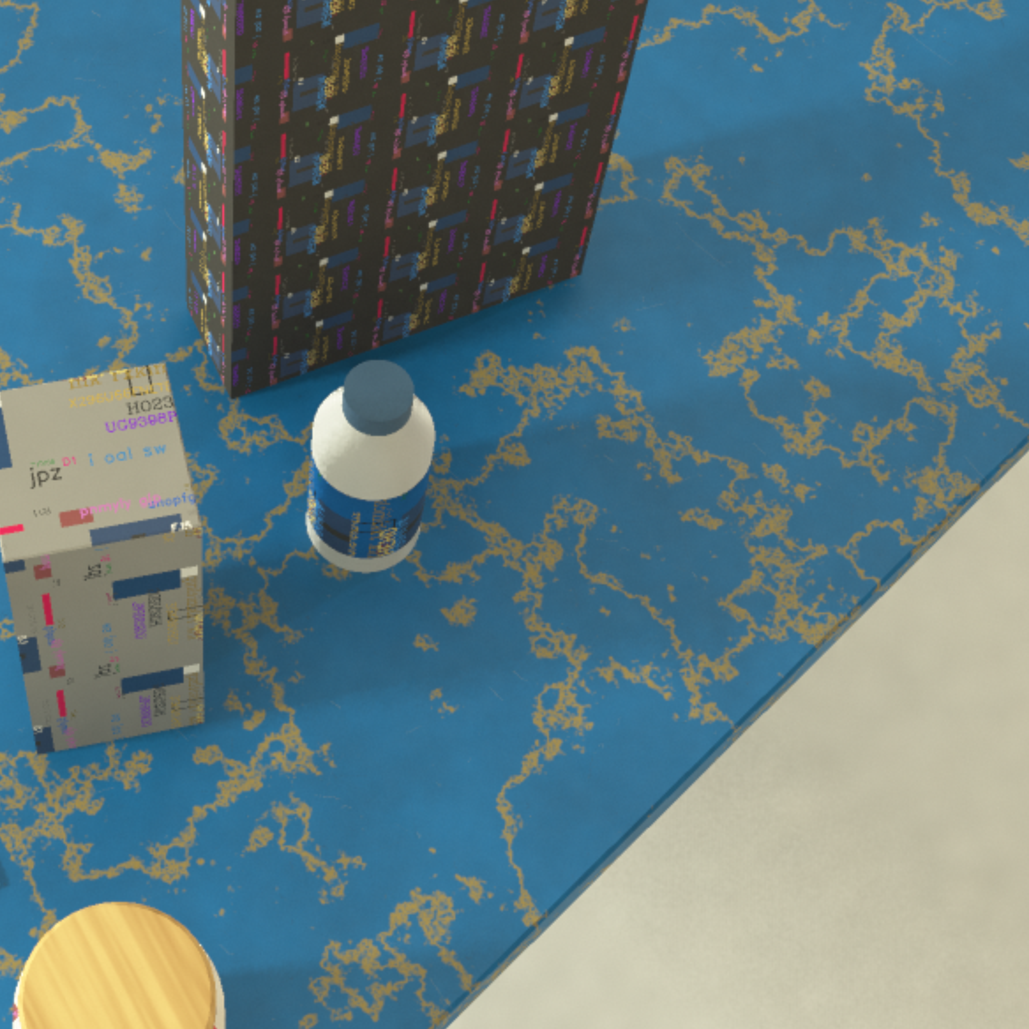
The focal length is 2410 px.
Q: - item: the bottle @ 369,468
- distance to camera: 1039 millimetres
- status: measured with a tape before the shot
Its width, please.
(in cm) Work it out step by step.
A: Distance from the camera ~ 103.9 cm (given)
Edge pixels: (311, 461), (429, 470)
Size in pixels = sqrt((429 - 311)**2 + (470 - 461)**2) = 118 px
True size = distance from the camera * size in pixels / focal length = 103.9 * 118 / 2410 = 5.1 cm
